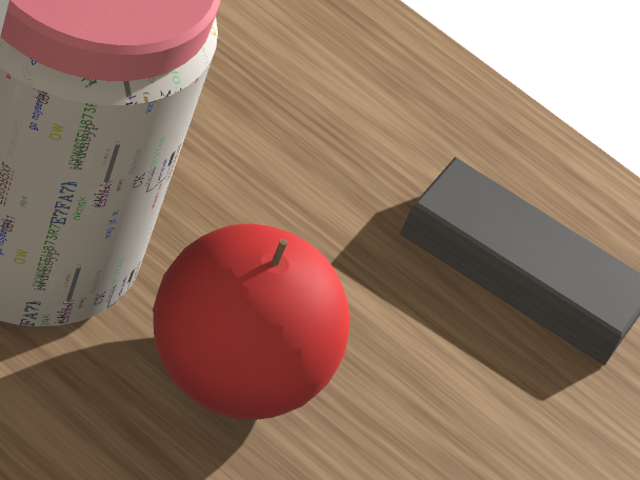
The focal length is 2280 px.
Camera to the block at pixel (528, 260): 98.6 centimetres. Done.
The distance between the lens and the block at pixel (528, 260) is 98.6 centimetres.
